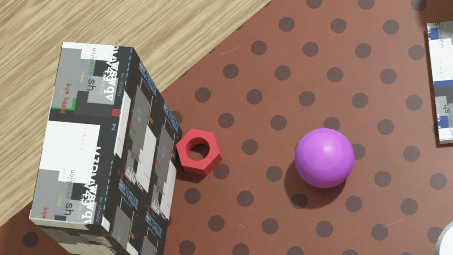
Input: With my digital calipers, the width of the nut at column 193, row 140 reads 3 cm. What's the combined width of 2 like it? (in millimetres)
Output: 60 mm
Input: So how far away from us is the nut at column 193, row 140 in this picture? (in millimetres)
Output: 939 mm
